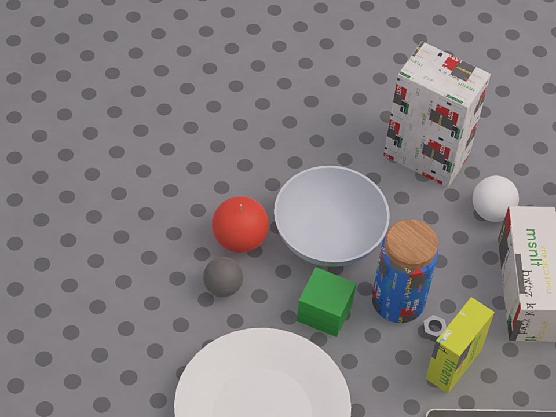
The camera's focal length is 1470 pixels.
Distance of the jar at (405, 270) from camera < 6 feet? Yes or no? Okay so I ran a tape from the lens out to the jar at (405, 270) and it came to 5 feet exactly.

Yes

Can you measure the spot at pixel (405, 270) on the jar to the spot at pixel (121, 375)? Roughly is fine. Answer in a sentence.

The 3D distance between the spot at pixel (405, 270) on the jar and the spot at pixel (121, 375) comes to 1 foot.

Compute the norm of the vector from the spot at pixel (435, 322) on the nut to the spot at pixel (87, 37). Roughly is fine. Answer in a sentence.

In the real scene, the spot at pixel (435, 322) on the nut and the spot at pixel (87, 37) are separated by 2 feet, point to point.

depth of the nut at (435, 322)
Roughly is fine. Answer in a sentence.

The range from the camera to the nut at (435, 322) is 5 feet.

